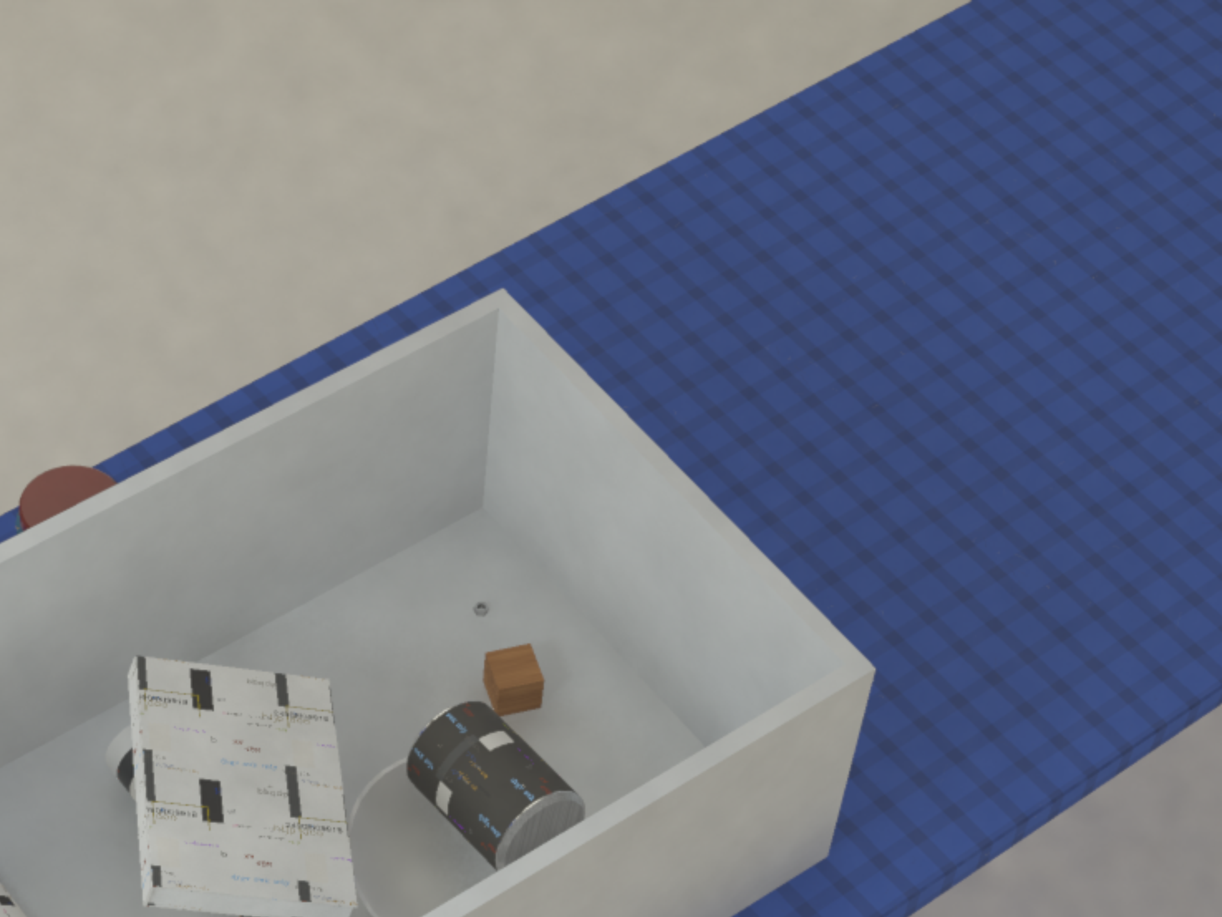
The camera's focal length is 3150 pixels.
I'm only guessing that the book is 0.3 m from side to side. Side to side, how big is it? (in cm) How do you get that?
Depth: about 197.9 cm
Opposite edges: (136, 797), (341, 783)
Span in pixels = sqrt((341 - 136)^2 + (797 - 783)^2) = 205 px
Real span = depth * span in pixels / focal length = 197.9 * 205 / 3150 = 12.9 cm
